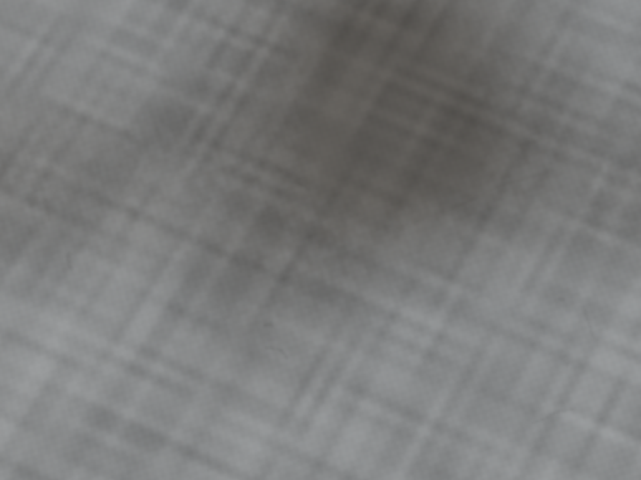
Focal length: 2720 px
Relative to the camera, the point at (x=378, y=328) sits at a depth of 70cm.
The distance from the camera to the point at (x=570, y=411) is 68cm.
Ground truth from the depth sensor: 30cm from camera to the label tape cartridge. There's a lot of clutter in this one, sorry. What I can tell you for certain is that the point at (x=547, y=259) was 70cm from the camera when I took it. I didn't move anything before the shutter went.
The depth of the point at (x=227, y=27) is 74cm.
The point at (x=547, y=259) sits 70cm from the camera.
